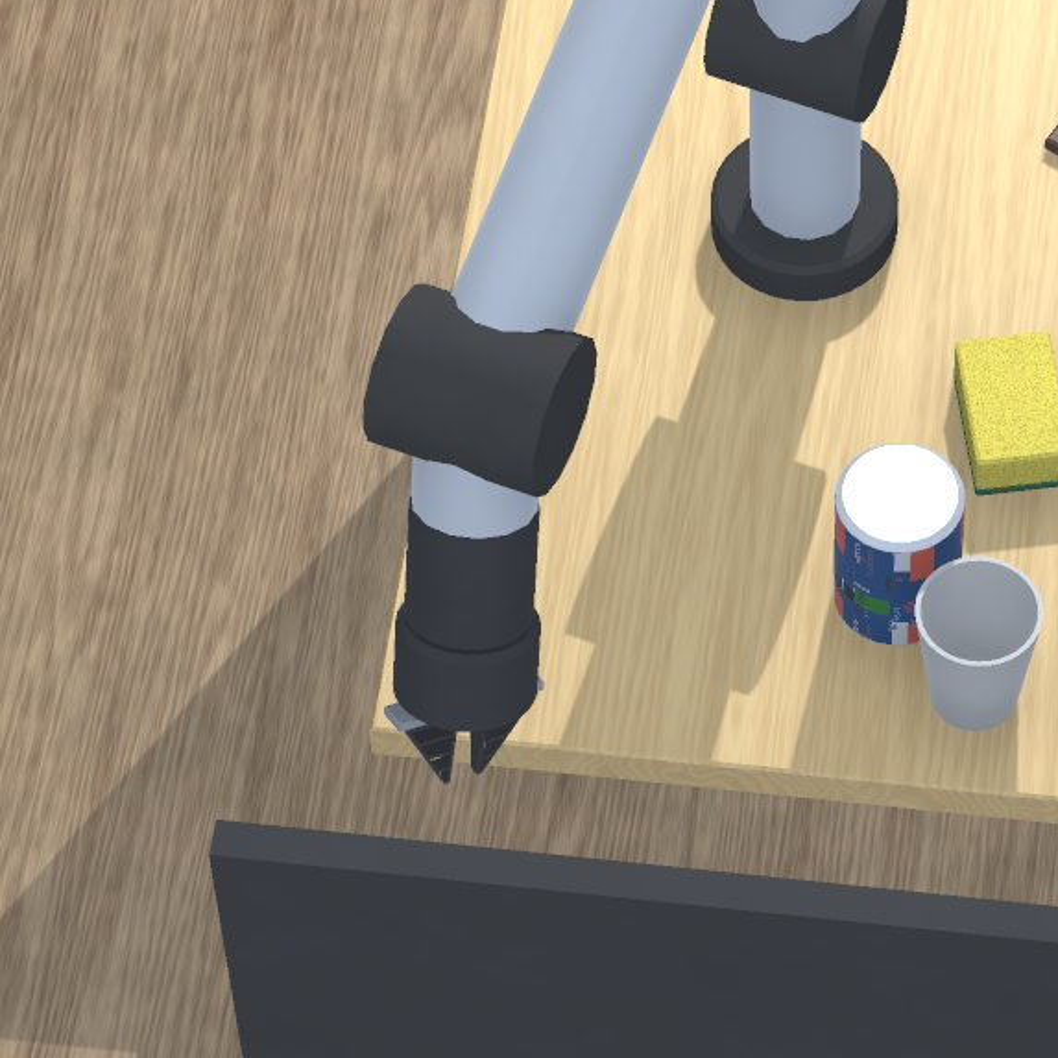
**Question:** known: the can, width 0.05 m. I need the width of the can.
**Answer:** 0.05 m wide.

